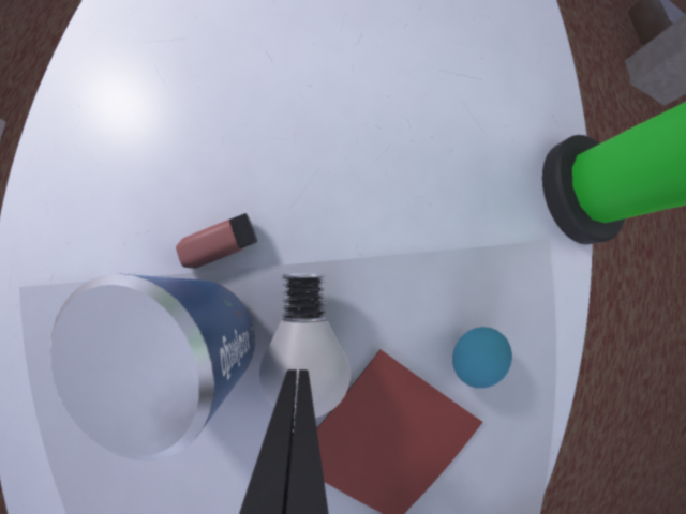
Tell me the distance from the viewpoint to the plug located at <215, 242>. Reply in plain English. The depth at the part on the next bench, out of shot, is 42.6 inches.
8 inches or so.
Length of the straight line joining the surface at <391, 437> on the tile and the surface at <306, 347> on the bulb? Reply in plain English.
~4 inches
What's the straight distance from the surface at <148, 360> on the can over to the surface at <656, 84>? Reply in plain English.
Estimated: 93.8 inches.
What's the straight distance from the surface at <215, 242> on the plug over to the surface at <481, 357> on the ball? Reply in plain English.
It's about 6.8 inches.
